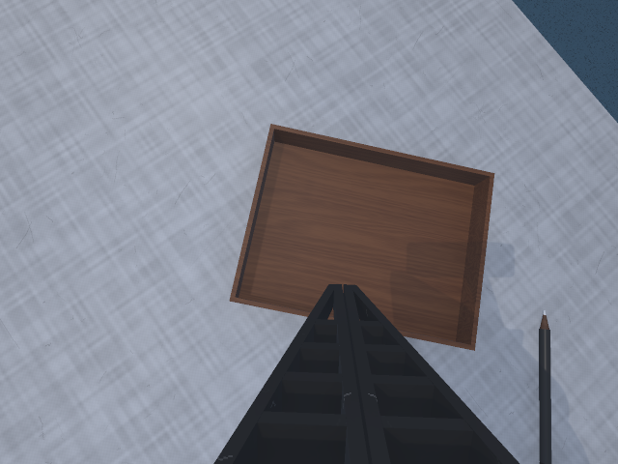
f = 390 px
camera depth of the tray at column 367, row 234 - 317 millimetres
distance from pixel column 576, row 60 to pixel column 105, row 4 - 1437 millimetres
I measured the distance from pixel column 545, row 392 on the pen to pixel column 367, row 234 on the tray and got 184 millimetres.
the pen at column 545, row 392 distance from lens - 300 millimetres
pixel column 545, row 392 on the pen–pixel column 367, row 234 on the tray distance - 184 millimetres
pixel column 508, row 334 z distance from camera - 314 millimetres
